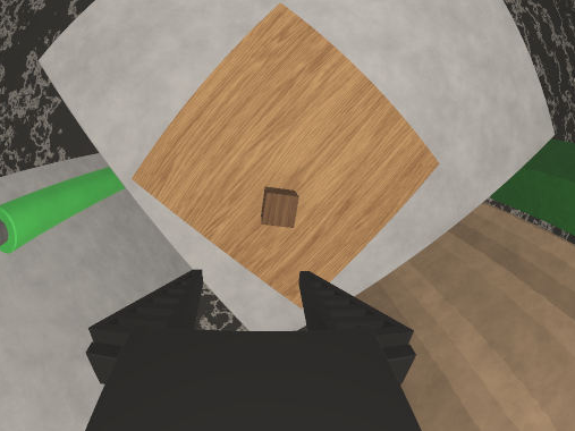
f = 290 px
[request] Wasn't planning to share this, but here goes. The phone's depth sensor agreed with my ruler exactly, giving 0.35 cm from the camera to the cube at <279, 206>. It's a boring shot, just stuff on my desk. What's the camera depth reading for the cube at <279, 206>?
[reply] About 0.35 metres, going by the photo. Is 0.35 cm a typo?
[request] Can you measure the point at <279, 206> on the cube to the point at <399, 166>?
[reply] 0.19 metres
